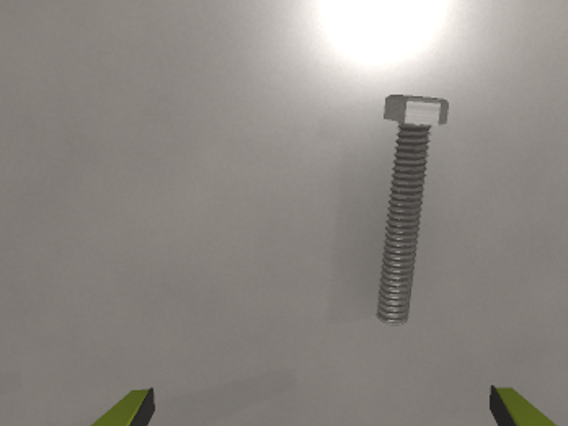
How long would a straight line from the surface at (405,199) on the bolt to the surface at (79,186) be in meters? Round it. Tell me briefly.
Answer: roughly 0.08 m
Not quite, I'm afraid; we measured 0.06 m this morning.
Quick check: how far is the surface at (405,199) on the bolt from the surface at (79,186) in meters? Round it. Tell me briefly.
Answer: I get 0.06 m.
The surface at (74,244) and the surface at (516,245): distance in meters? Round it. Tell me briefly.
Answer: I get 0.09 m.
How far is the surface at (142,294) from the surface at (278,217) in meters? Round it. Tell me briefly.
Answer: Straight line: 0.03 m.
